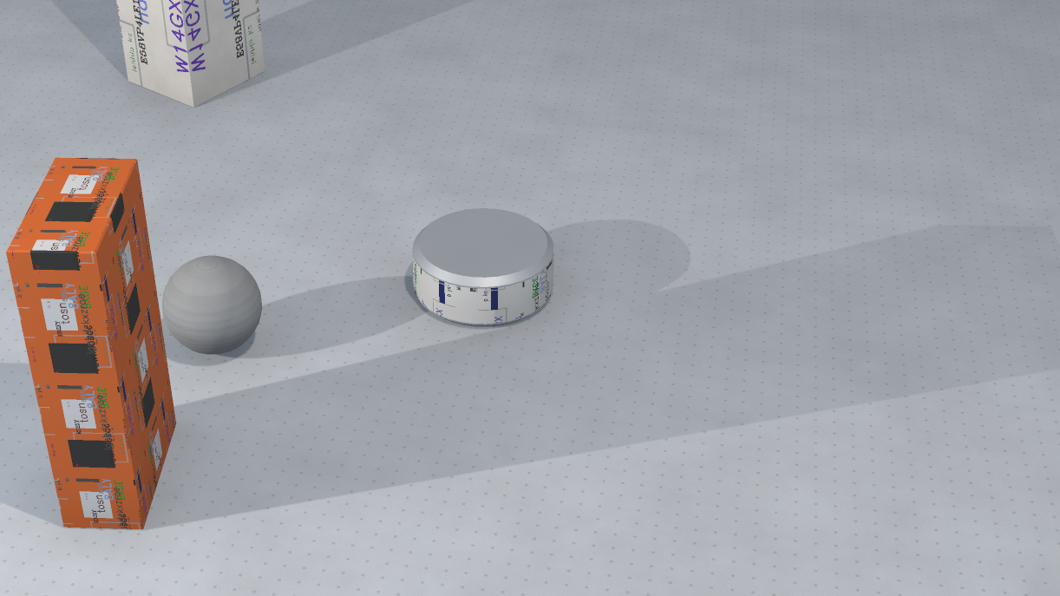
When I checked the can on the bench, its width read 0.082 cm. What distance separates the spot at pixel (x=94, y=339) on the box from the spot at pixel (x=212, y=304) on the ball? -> About 0.157m.
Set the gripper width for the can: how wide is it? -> About 0.082m, going by the photo. Is 0.082 cm a typo?
